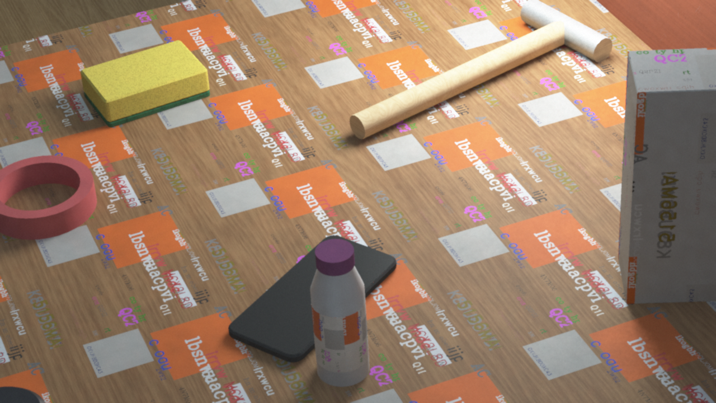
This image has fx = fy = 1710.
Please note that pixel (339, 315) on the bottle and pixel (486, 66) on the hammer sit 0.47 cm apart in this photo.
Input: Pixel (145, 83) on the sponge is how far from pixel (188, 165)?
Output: The distance is about 0.11 m.
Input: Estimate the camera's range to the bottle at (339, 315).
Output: Depth: 1.32 m.
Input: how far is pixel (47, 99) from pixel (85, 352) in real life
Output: Roughly 0.41 m.
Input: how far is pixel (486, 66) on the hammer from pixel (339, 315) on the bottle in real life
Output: About 0.47 m, going by the photo. Is 0.47 cm a typo?
